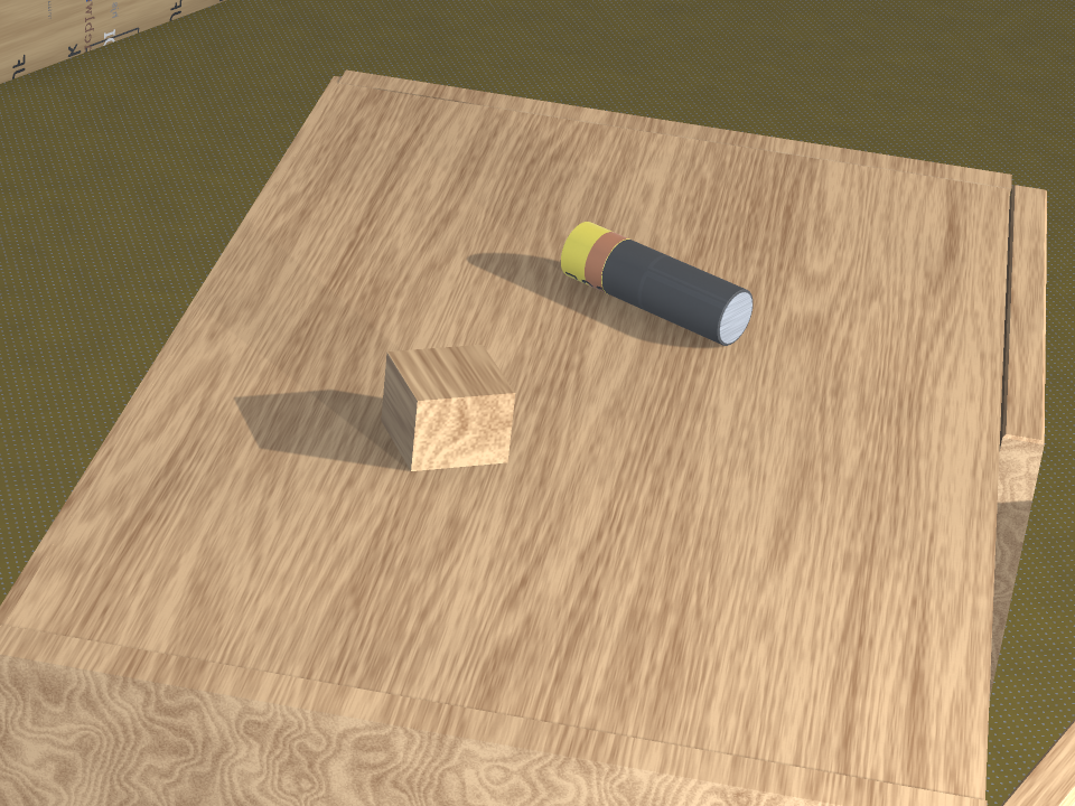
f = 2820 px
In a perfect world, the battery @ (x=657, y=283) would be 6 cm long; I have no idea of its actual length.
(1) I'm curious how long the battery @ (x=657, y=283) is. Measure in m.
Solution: 0.073 m.
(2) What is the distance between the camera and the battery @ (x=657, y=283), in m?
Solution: 0.98 m.
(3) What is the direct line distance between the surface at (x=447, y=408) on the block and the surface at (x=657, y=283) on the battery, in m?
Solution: 0.134 m.
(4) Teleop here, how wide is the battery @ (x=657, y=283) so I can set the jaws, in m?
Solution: 0.02 m.
